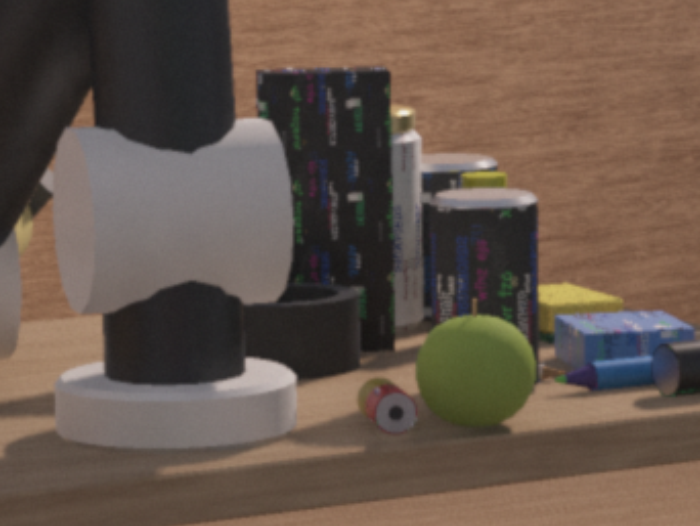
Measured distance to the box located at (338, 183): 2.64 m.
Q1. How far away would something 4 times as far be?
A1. That comes to 10.56 m.

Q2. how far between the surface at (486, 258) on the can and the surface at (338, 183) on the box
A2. Straight line: 0.23 m.

